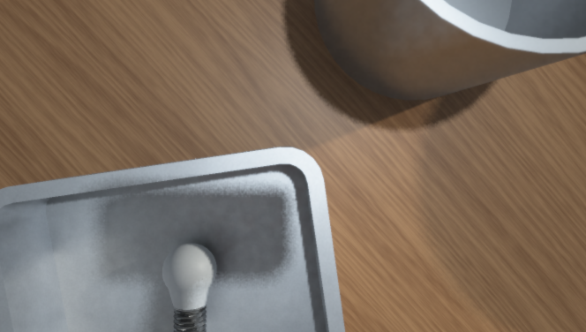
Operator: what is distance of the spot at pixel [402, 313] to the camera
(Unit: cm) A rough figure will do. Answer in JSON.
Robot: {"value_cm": 19}
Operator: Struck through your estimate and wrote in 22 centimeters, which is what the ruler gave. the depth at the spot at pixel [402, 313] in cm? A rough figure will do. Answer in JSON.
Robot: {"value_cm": 22}
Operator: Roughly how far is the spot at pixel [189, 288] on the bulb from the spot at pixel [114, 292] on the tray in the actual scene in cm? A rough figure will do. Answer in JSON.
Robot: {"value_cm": 5}
